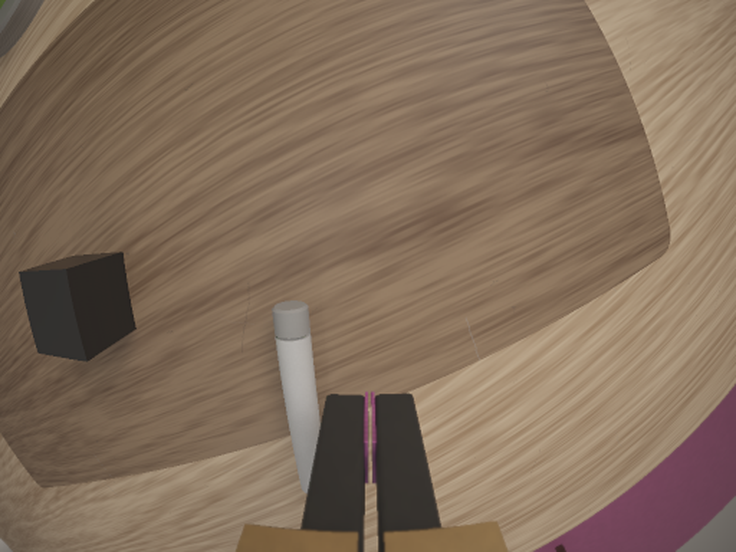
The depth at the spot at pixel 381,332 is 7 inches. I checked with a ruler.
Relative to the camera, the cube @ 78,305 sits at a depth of 5 inches.
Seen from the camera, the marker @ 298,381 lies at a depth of 6 inches.
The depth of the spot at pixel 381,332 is 7 inches.
